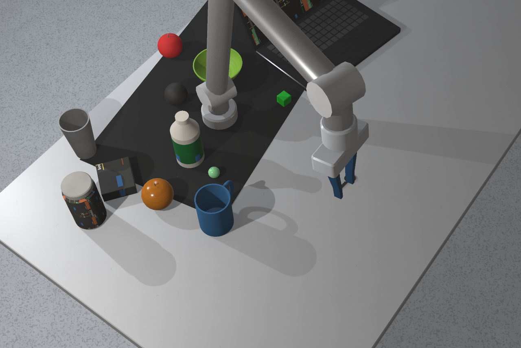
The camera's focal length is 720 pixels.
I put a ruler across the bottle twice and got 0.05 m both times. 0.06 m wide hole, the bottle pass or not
yes
